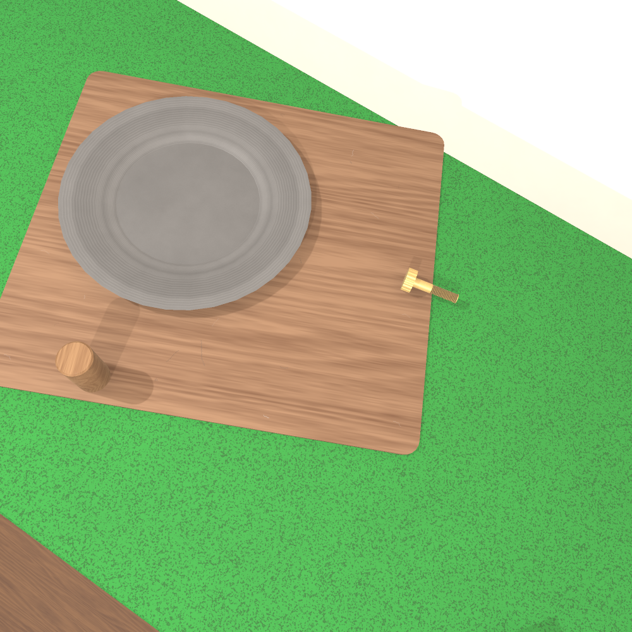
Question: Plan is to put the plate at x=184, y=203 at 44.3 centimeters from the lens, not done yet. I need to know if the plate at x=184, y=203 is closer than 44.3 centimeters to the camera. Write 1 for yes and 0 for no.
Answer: 0

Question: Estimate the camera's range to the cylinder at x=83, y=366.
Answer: 46.4 centimeters

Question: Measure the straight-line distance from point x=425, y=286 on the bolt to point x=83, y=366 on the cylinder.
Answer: 32.6 centimeters

